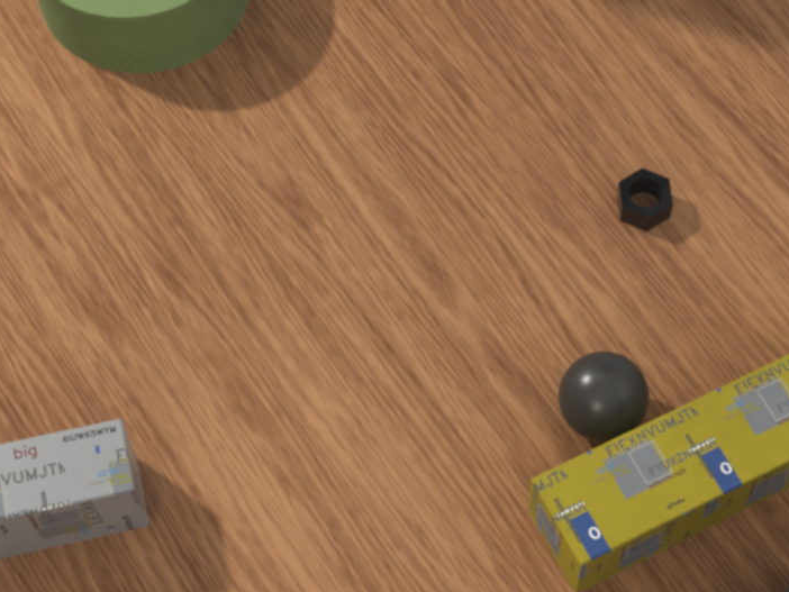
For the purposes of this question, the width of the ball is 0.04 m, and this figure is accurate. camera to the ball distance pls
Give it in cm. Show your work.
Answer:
True size = 4.0 cm, as given
Opposite edges: (562, 415), (643, 375)
Size in pixels = sqrt((643 - 562)^2 + (415 - 375)^2) = 90 px
Focal length: about 1870 px
Depth = focal length * true size / size in pixels = 1870 * 4.0 / 90 = 83.1 cm
